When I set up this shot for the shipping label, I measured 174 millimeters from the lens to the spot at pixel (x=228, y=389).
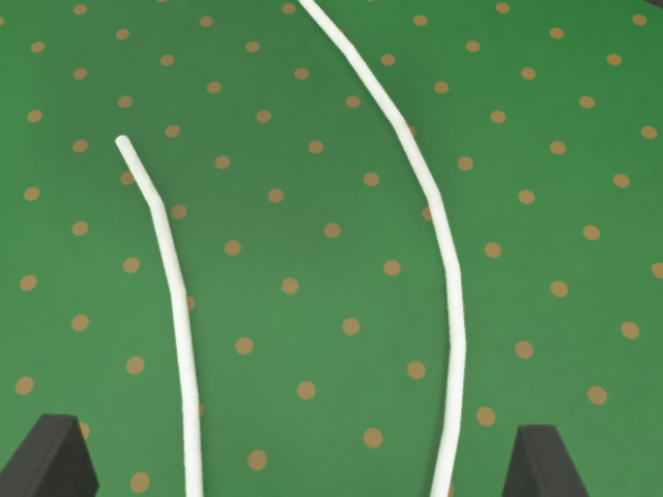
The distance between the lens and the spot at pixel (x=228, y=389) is 174 millimeters.
